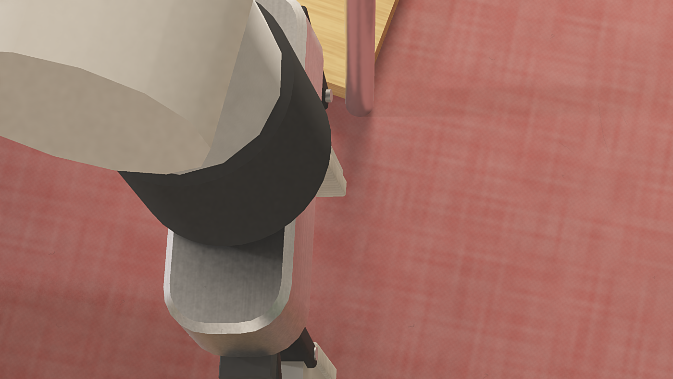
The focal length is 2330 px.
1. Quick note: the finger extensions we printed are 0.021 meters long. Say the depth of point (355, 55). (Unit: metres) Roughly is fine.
1.14 meters
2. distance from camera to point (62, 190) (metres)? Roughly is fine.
1.21 meters
